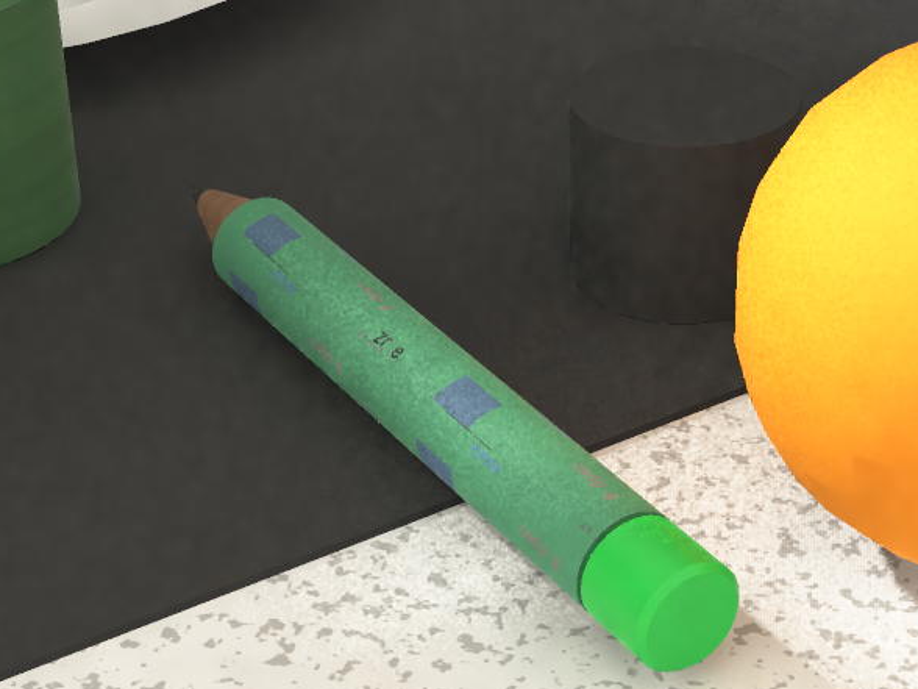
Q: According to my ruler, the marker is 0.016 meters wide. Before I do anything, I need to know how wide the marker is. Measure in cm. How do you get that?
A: Real size ≈ 1.6 cm, as given
There's nothing to calculate: the width is 1.6 cm.
